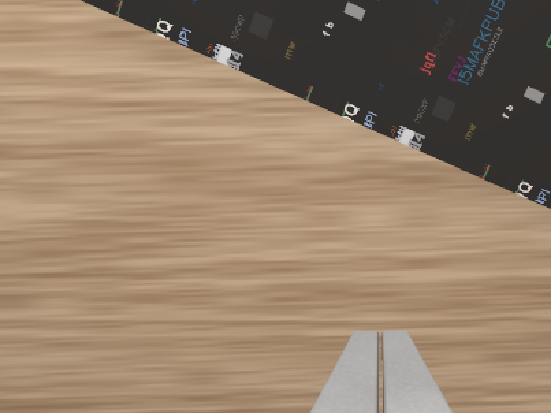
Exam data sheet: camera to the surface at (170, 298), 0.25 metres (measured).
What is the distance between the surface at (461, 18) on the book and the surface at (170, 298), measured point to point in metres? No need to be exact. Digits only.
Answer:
0.16
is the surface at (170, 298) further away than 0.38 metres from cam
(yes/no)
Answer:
No
